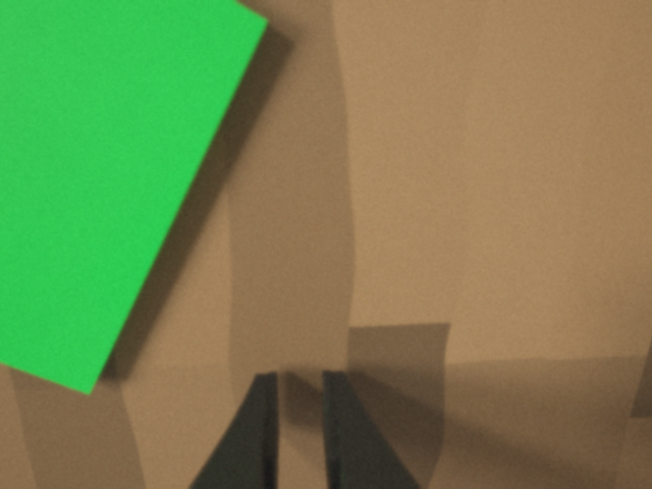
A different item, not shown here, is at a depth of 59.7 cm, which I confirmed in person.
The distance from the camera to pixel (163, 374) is 9.8 cm.
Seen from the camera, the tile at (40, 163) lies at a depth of 7.6 cm.
